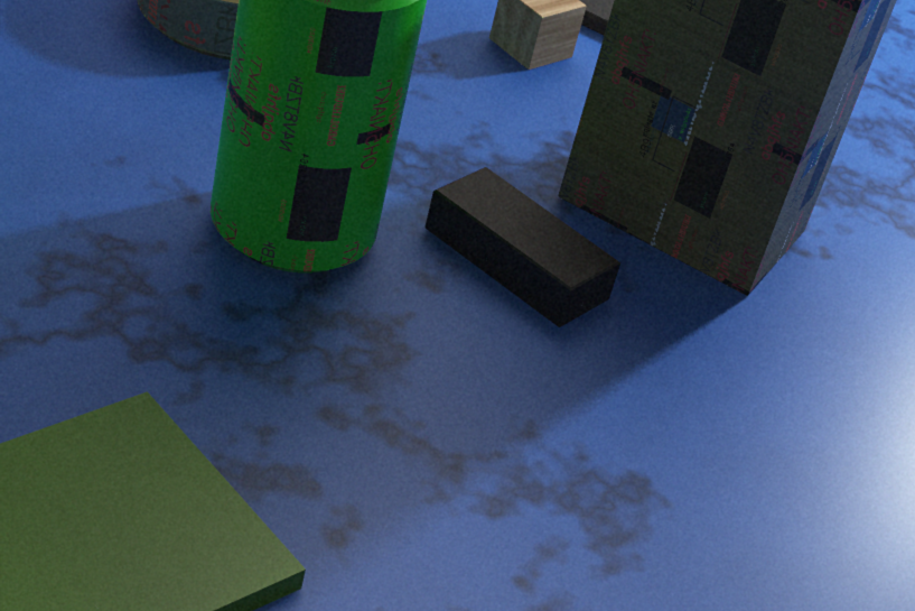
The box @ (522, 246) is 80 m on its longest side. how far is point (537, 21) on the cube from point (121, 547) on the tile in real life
about 372 millimeters

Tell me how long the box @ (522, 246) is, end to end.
That 80 m doesn't fit this picture. I'd estimate 80 millimeters.

